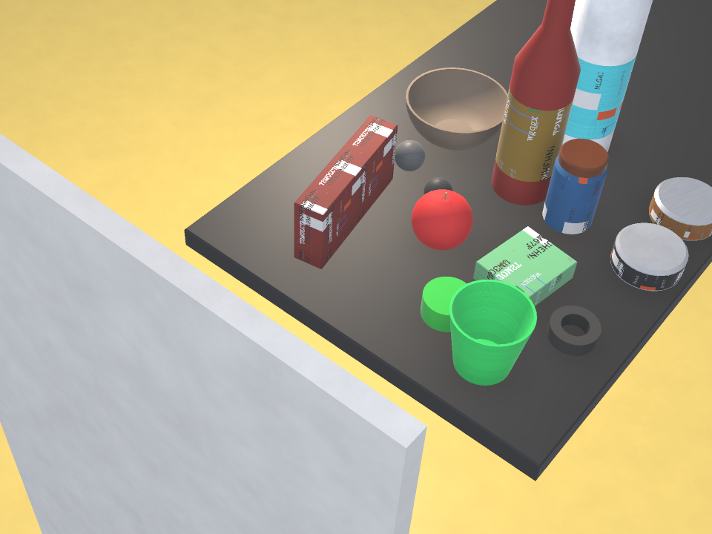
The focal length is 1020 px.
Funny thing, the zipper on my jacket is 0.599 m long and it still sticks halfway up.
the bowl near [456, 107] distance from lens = 1.389 m
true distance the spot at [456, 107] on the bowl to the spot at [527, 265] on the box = 0.312 m
